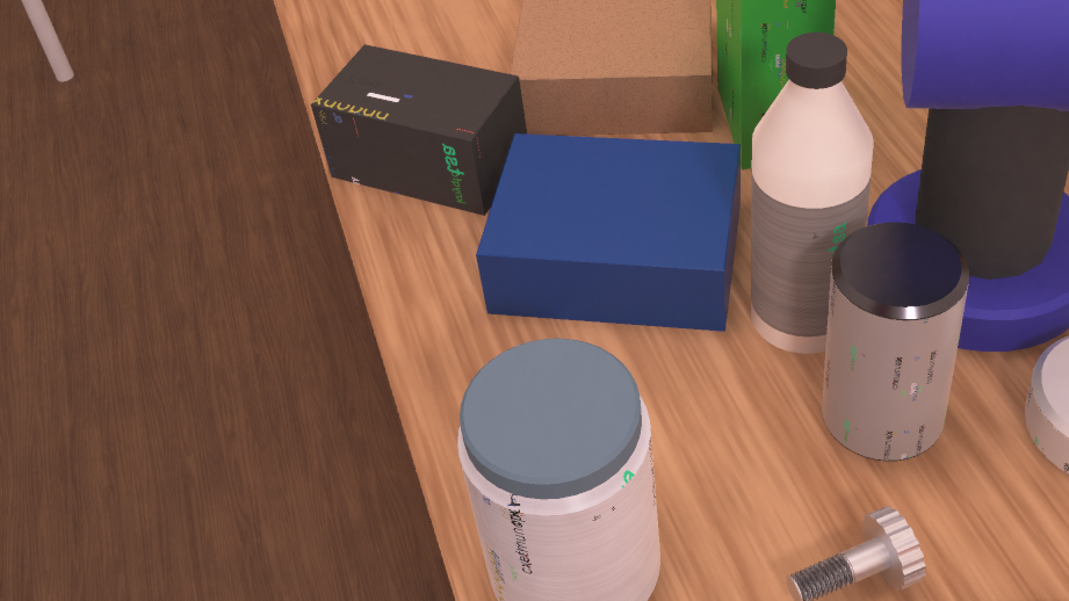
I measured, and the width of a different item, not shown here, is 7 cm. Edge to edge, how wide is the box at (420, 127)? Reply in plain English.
The width of the box at (420, 127) is 13.3 cm.

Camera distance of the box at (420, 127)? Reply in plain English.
The camera is separated from the box at (420, 127) by 83.4 cm.

